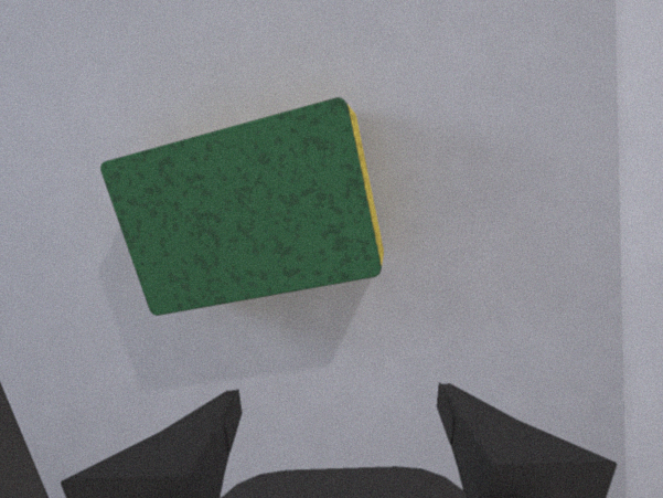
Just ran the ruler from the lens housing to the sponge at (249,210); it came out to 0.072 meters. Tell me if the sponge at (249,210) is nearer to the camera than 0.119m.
yes

